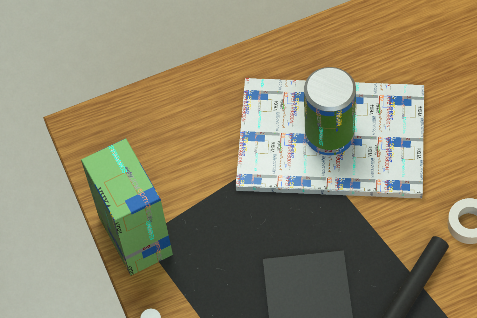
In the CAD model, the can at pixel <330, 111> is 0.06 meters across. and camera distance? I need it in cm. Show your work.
True size ≈ 6.0 cm, as given
Edge pixels: (304, 111), (355, 111)
Apparent size = 355 - 304 = 51 px
Focal length ≈ 1400 px
Distance = focal length · true size / apparent size = 1400 · 6.0 / 51 = 164.7 cm
